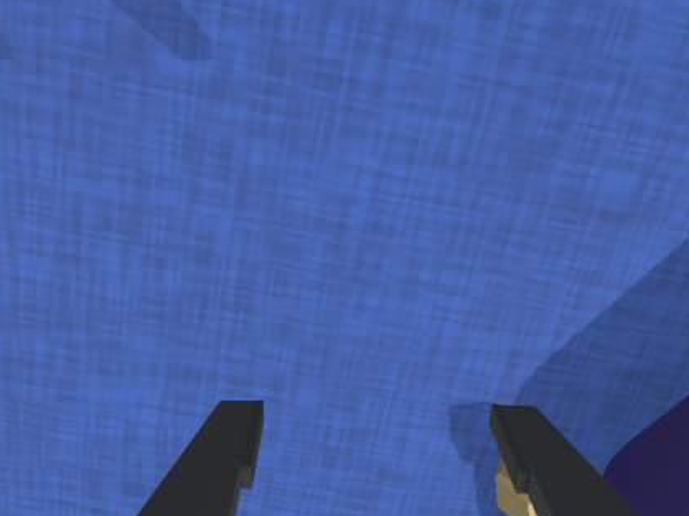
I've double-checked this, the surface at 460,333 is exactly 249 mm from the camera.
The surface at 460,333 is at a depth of 249 mm.
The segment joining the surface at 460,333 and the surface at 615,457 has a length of 109 mm.
